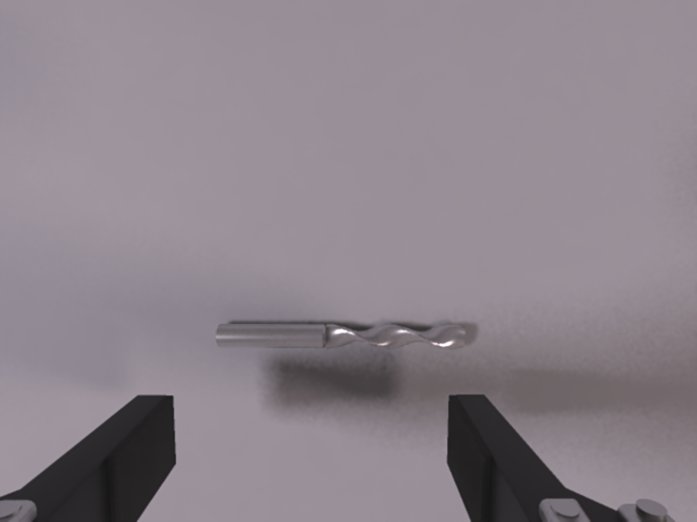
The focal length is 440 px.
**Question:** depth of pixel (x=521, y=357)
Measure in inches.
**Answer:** roughly 6.3 inches

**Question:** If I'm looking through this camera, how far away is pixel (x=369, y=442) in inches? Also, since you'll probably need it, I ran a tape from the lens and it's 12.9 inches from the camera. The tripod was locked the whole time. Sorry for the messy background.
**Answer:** 12.9 inches

